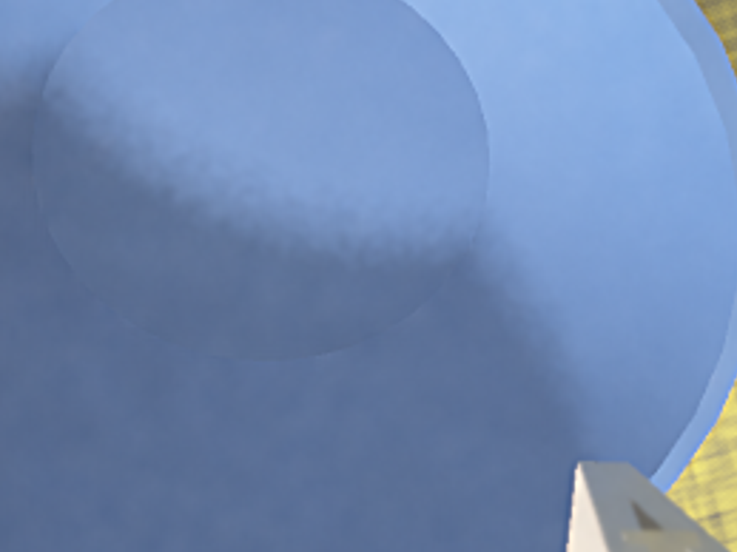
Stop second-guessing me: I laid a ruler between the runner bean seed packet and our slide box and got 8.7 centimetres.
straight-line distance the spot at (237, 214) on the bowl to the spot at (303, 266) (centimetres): 1.2
